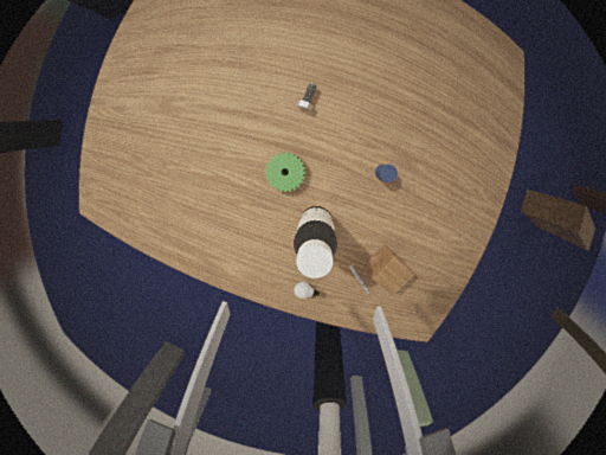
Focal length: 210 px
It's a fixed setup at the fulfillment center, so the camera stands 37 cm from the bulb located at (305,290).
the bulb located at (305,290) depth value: 37 cm.
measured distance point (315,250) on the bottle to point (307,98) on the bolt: 23.6 cm.
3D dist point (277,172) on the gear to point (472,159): 36.9 cm.
